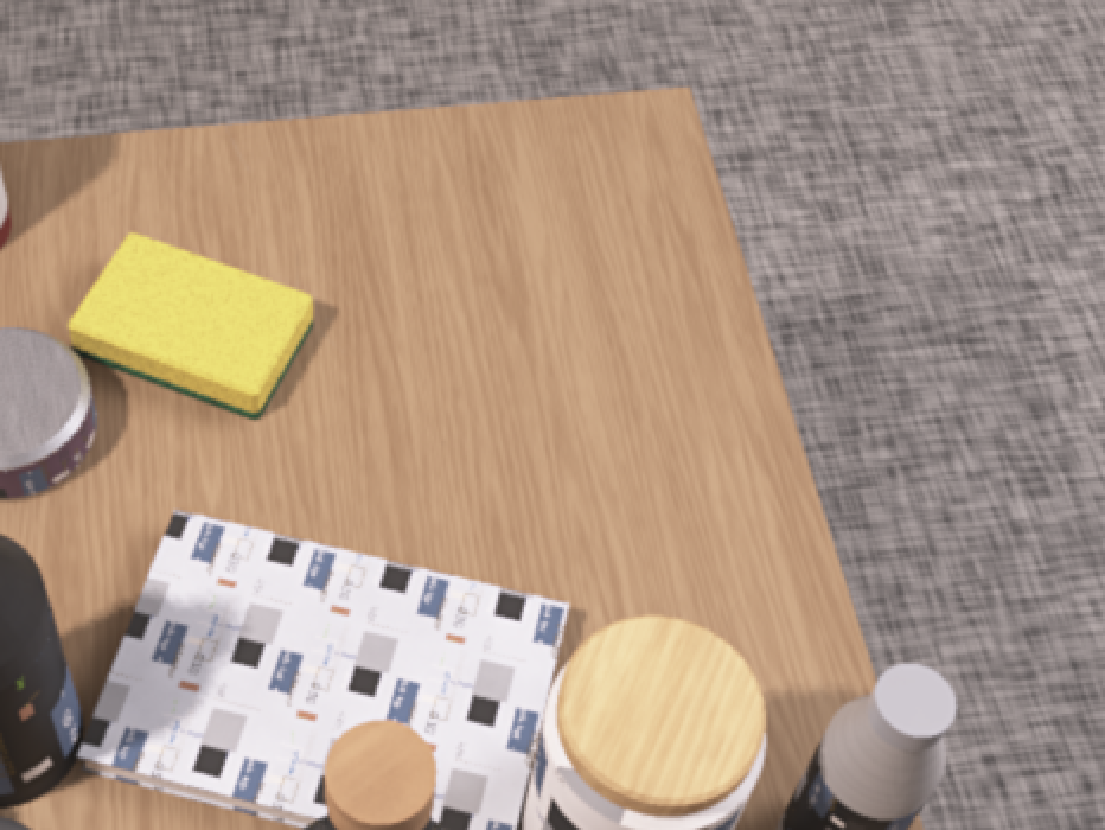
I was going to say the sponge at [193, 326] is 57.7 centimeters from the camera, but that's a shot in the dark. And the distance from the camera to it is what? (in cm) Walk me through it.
Actual span ≈ 11.0 cm
Edge pixels: (94, 288), (292, 361)
Span in pixels = √((292 - 94)² + (361 - 288)²) = 211 px
Focal length ≈ 1790 px
Depth = focal length · actual span / span in pixels = 1790 · 11.0 / 211 = 93.3 cm
